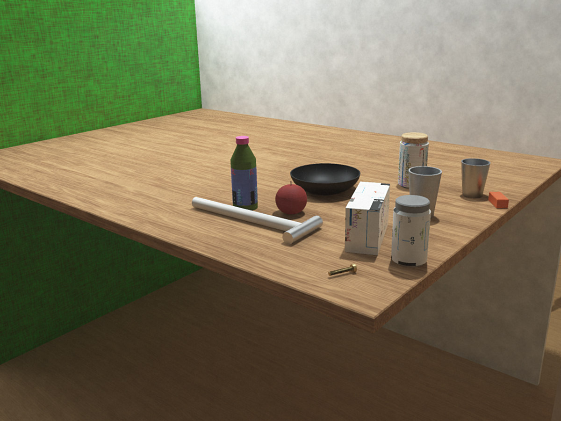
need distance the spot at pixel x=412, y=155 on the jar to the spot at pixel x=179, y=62 140.7cm
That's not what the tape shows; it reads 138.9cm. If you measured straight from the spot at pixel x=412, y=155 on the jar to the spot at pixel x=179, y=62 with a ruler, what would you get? 138.9cm
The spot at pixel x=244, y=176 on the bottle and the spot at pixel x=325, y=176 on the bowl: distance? 29.8cm
